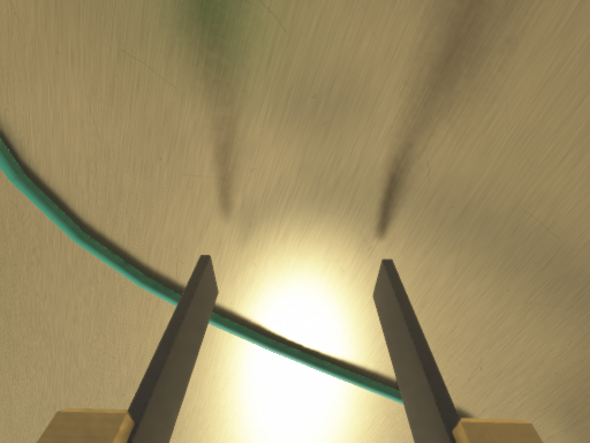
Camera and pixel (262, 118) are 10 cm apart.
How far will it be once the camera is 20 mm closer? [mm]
That would be 80 mm.
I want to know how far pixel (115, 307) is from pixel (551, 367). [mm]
227 mm
